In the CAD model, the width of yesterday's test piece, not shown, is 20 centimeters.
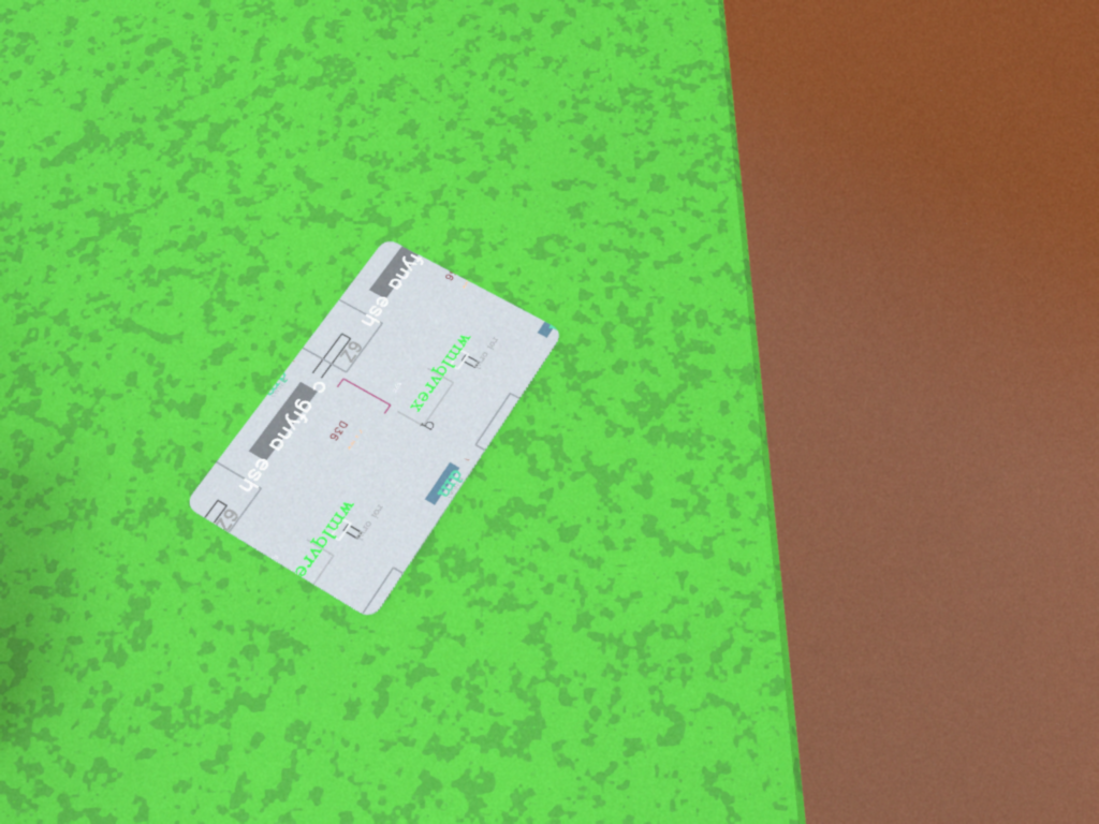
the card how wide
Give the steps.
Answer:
Distance from the camera ≈ 29.8 cm
Edges: (290, 363), (465, 479)
Apparent size = √((465 - 290)² + (479 - 363)²) = 210 px
Focal length ≈ 1220 px
Real size = distance from the camera × apparent size / focal length = 29.8 × 210 / 1220 = 5.1 cm
